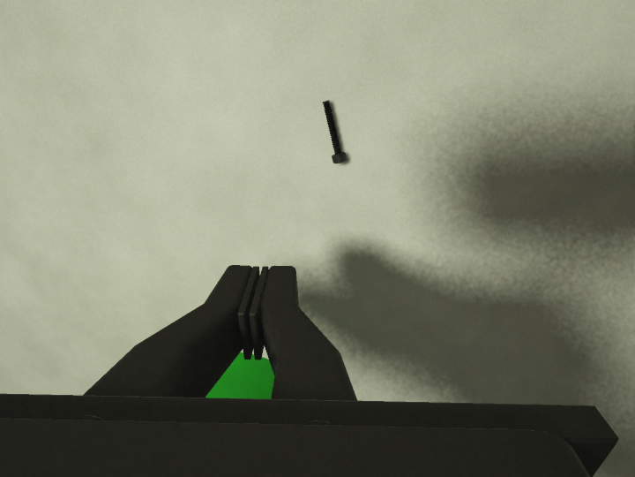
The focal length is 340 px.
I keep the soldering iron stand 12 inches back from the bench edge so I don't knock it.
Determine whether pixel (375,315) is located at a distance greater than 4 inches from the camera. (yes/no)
Yes.
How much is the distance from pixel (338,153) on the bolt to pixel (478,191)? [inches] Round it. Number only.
2
